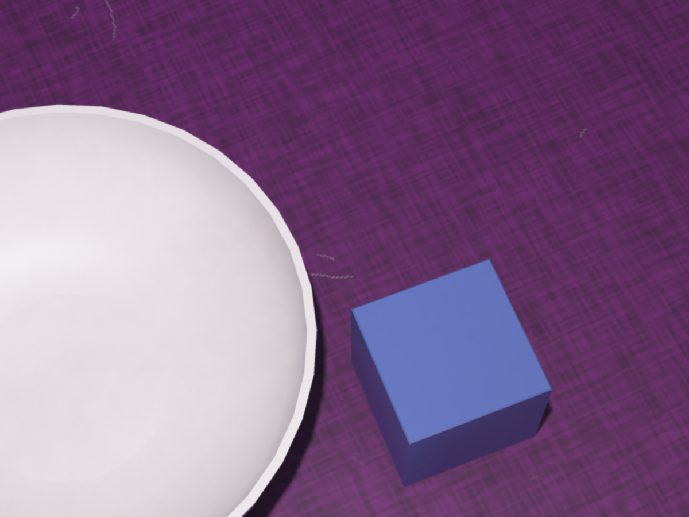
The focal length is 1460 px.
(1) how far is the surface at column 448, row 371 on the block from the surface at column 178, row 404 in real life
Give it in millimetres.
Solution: Approx. 101 millimeters
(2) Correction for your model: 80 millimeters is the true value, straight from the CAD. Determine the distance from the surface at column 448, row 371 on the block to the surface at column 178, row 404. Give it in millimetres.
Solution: 80 millimeters
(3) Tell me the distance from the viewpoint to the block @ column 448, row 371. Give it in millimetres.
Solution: Approx. 368 millimeters
